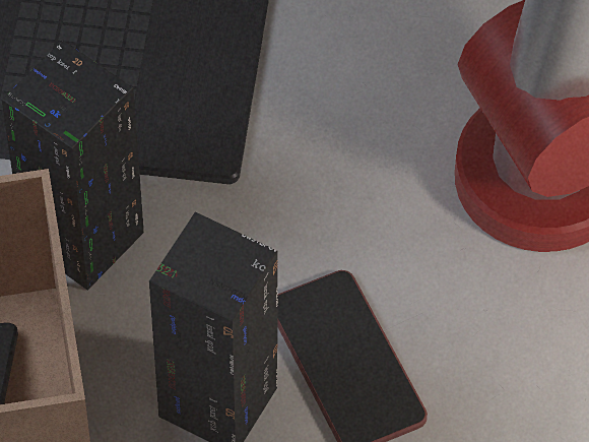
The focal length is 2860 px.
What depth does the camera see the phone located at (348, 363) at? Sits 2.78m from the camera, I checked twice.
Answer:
2.78m.
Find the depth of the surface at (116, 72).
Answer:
2.95m.
